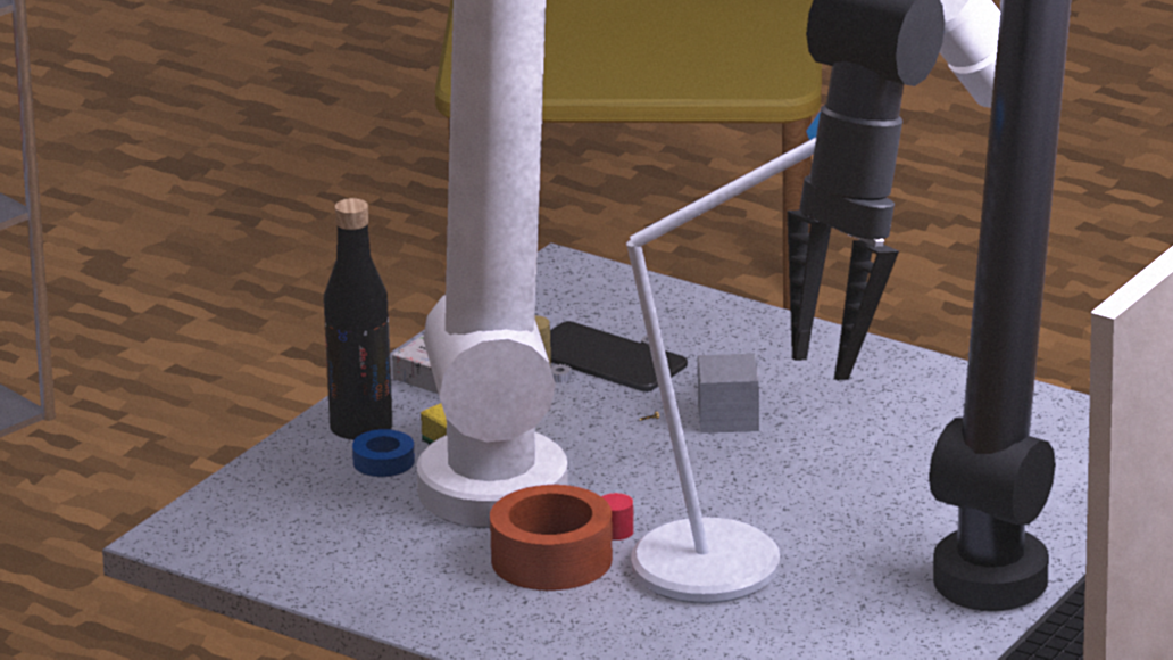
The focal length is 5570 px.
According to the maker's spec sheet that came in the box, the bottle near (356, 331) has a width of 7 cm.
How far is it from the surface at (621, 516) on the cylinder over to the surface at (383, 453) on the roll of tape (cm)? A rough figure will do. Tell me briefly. I get 31 cm.
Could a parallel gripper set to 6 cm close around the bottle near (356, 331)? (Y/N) N
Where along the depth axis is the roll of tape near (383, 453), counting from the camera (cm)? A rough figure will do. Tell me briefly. 612 cm from the camera.
